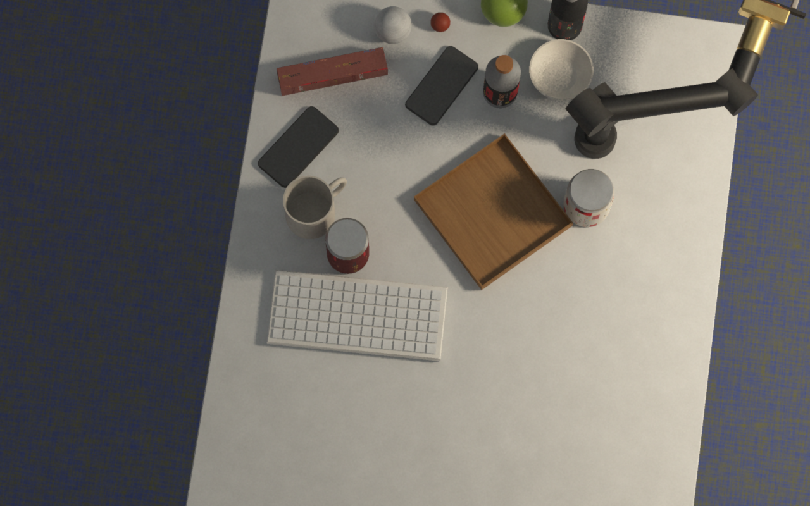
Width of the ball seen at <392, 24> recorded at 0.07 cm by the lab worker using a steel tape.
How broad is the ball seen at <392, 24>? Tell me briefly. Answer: 0.07 cm can't be right. It looks like about 0.07 metres.
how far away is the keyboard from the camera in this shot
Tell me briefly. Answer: Roughly 4.09 metres.
